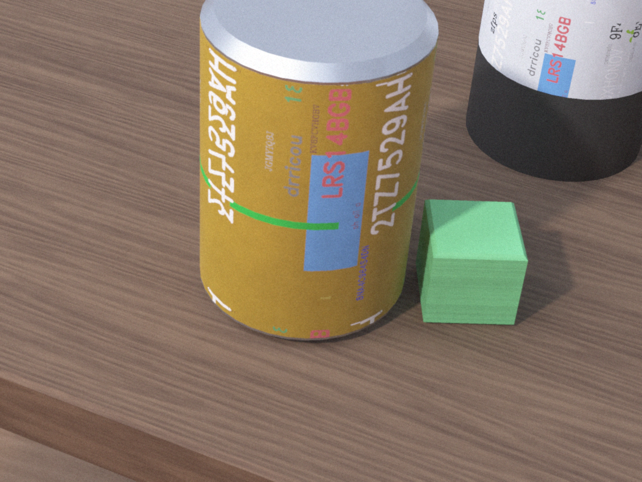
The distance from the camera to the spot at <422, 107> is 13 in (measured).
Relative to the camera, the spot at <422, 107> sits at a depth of 13 in.
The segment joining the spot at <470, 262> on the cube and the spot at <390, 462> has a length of 2.6 in.
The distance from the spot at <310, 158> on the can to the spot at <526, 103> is 5.1 in.
